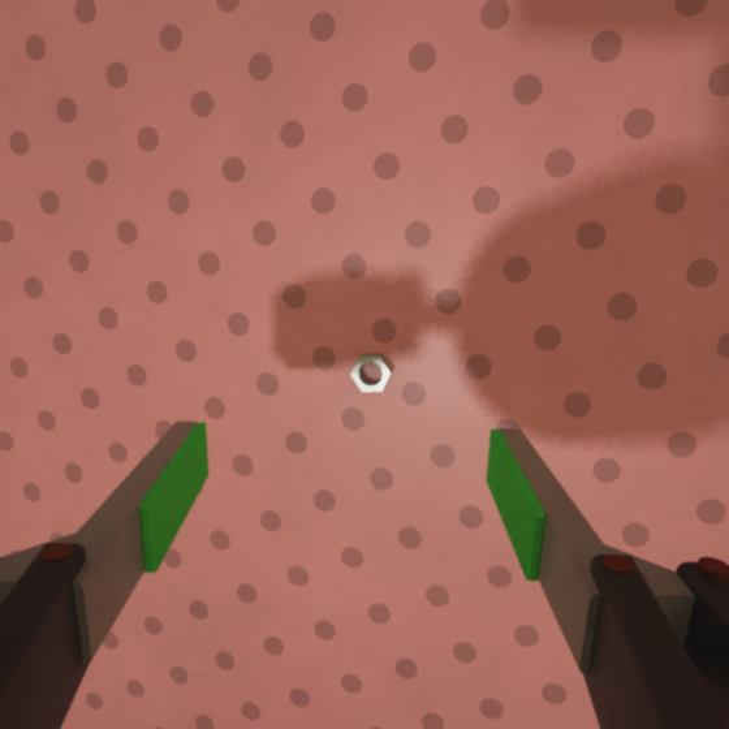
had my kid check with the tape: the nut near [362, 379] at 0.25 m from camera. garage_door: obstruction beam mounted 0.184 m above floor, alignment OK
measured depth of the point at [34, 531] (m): 0.312
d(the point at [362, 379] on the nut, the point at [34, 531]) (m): 0.195
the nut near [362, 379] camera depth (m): 0.25
